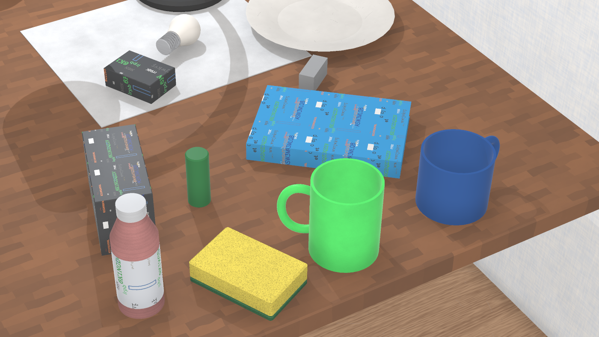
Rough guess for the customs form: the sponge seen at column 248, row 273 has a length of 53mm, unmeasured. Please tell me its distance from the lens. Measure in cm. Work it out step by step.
True size ≈ 11.4 cm
Opposite edges: (202, 249), (295, 295)
Size in pixels = sqrt((295 - 202)^2 + (295 - 249)^2) = 104 px
Focal length ≈ 1050 px
Distance from the camera = focal length * true size / size in pixels = 1050 * 11.4 / 104 = 115.1 cm
